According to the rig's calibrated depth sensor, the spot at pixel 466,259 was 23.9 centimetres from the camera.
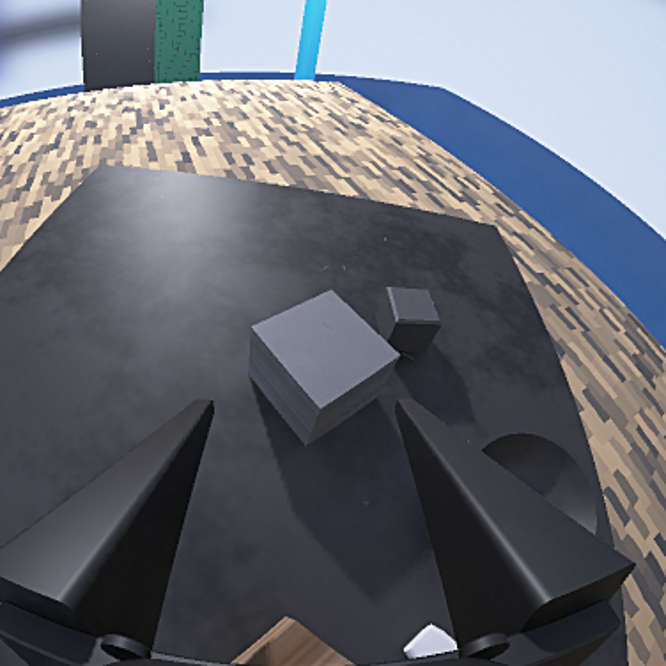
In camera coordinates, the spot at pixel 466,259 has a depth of 23.9 centimetres.
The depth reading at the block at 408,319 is 16.2 centimetres.
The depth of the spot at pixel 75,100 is 32.9 centimetres.
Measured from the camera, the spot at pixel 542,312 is 22.2 centimetres away.
